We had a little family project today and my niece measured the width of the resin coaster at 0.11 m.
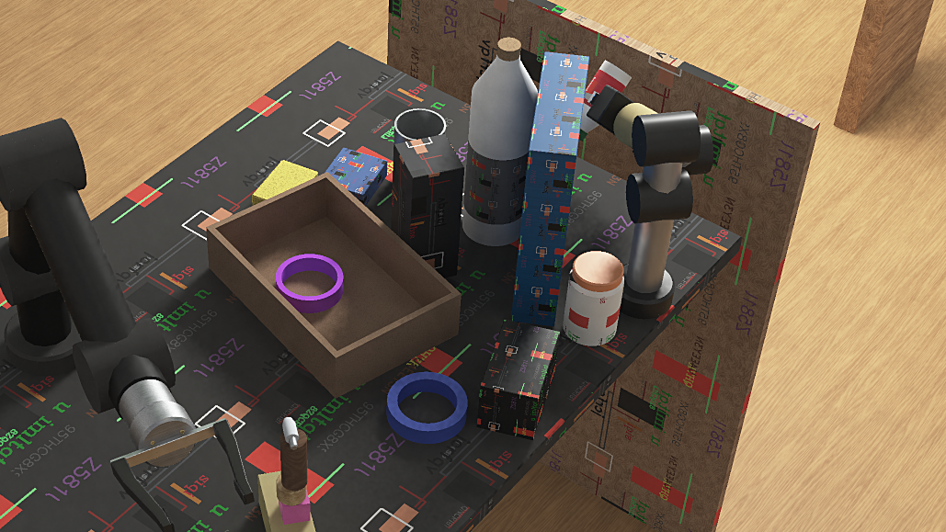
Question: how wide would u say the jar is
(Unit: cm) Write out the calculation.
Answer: Distance from the camera ≈ 224.4 cm
Opposite edges: (567, 294), (619, 302)
Size in the image = sqrt((619 - 567)^2 + (302 - 294)^2) = 53 px
Focal length ≈ 1740 px
True size = distance from the camera * size in the image / focal length = 224.4 * 53 / 1740 = 6.8 cm
